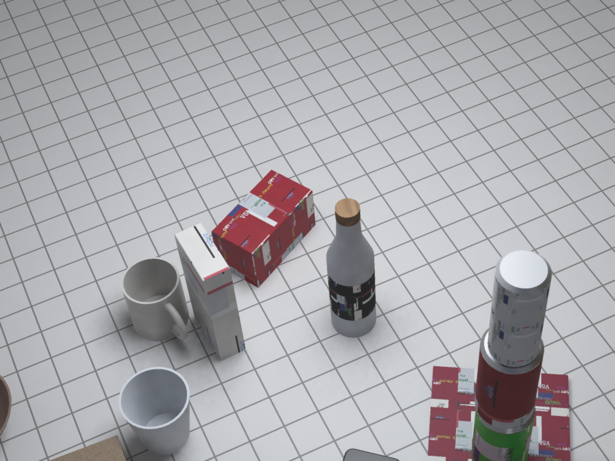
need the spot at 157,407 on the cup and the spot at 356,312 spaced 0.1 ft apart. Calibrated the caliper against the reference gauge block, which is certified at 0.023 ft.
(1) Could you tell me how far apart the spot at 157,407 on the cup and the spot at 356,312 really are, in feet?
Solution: ~0.9 ft
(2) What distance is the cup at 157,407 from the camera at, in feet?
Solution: ~4.7 ft
